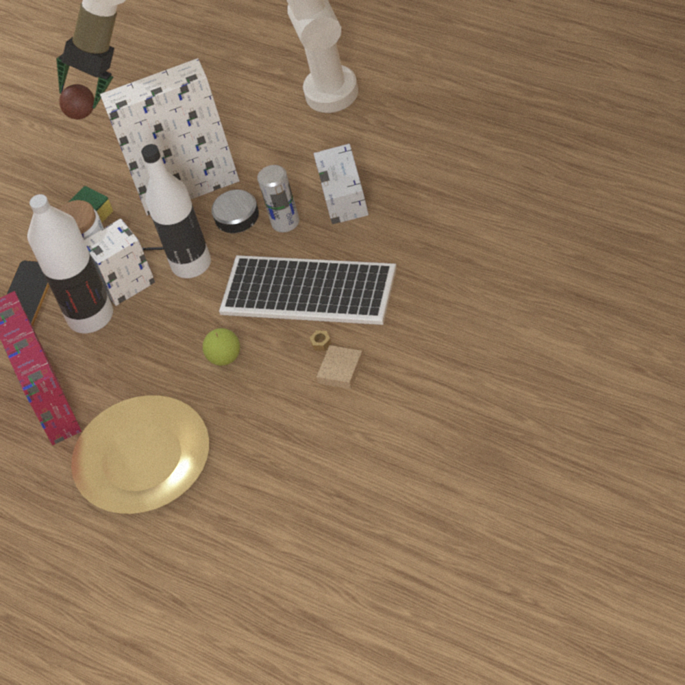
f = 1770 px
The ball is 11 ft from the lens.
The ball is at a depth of 11 ft.
